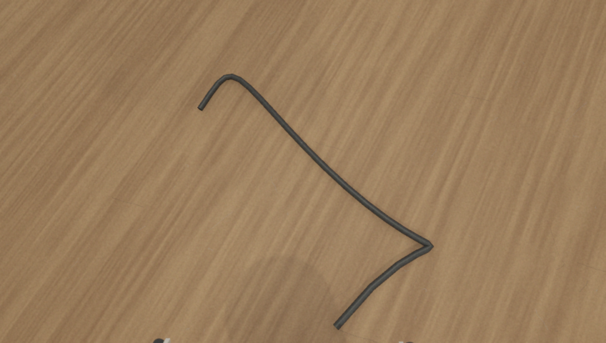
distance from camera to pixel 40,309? about 33 centimeters
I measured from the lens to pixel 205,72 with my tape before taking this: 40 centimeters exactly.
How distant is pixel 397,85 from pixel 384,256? about 16.6 centimeters
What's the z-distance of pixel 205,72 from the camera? 40 centimeters
